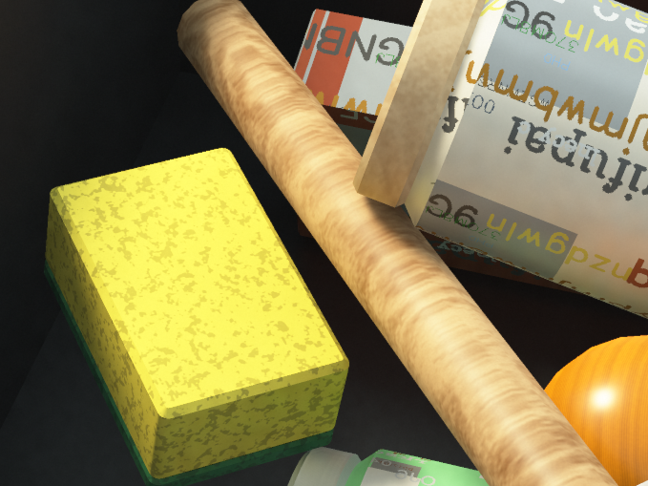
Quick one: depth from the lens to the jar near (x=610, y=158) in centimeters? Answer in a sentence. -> The camera sees the jar near (x=610, y=158) at a depth of 59.9 centimetres.
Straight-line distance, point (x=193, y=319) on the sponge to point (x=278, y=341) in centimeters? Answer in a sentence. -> The straight-line distance between point (x=193, y=319) on the sponge and point (x=278, y=341) is 2.4 centimetres.
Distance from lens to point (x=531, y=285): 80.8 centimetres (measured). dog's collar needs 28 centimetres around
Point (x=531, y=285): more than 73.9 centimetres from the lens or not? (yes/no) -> yes
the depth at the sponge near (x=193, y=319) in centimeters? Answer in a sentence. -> The camera sees the sponge near (x=193, y=319) at a depth of 63.9 centimetres.
